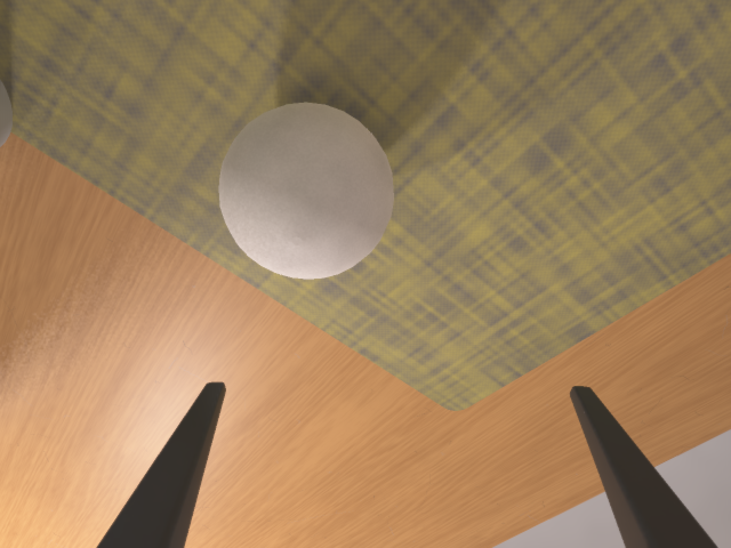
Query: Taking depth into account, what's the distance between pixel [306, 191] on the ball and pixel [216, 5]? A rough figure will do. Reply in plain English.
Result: Around 8 cm.
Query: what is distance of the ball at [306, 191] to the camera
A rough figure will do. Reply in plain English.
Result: Estimated at 15 cm.
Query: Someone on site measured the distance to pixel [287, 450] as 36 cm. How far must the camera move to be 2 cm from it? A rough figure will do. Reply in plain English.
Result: It works out to 34 cm.
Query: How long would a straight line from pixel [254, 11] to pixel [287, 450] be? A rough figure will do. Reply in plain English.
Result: I get 29 cm.
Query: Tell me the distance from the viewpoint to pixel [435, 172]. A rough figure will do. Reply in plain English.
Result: The depth is 22 cm.
